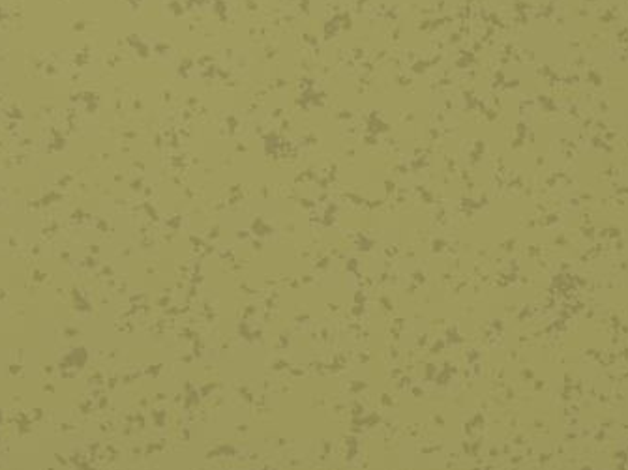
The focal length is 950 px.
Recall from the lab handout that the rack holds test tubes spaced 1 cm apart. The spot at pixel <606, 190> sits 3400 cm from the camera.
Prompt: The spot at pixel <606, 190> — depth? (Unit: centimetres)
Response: Roughly 13 cm. The 3400 cm figure must have the wrong number or unit.

